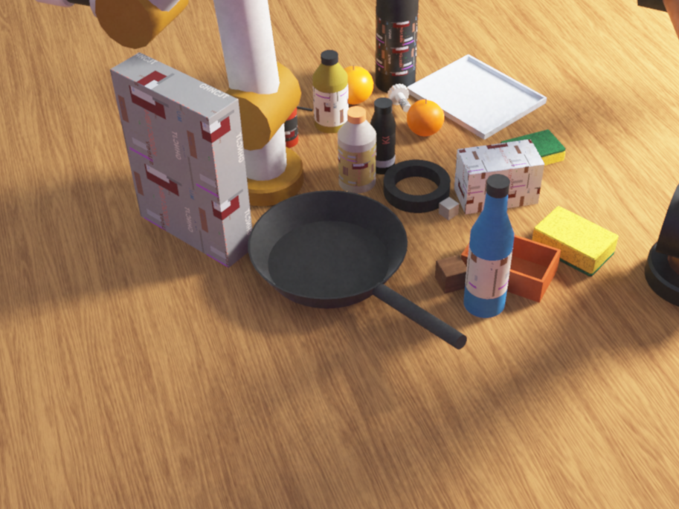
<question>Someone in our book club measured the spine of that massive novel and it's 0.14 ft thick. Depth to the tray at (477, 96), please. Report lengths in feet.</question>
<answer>approx. 6 ft</answer>
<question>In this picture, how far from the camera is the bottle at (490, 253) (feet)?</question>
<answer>approx. 4.4 ft</answer>
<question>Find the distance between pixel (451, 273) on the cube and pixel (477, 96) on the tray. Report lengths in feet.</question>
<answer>approx. 1.7 ft</answer>
